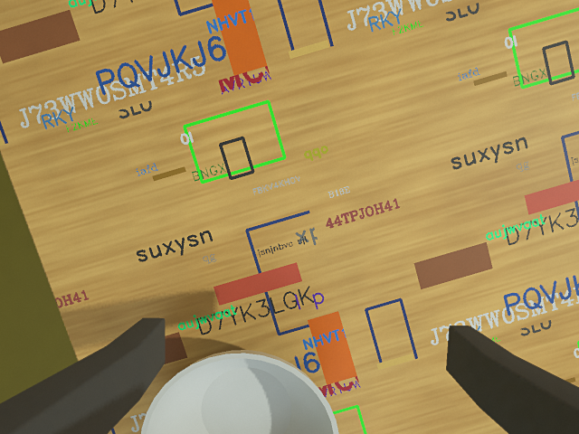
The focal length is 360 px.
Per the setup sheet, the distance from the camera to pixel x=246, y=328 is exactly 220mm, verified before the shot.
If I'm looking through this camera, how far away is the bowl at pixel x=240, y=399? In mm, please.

~220mm

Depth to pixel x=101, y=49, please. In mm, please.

~203mm

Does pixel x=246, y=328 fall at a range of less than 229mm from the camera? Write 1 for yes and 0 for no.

1

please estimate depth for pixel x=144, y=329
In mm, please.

~112mm

